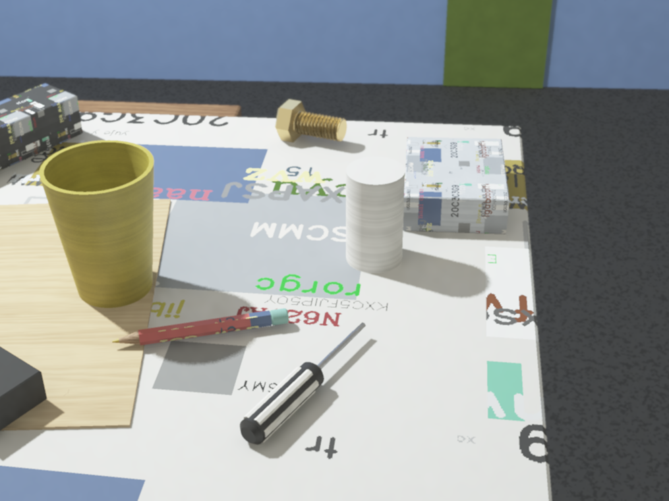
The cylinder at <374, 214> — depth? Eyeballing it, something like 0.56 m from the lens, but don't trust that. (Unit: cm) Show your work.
Actual size ≈ 8.0 cm
Edge pixels: (375, 157), (375, 272)
Size in pixels = 272 - 157 = 115 px
Focal length ≈ 1000 px
Depth = focal length × actual size / size in pixels = 1000 × 8.0 / 115 = 69.6 cm
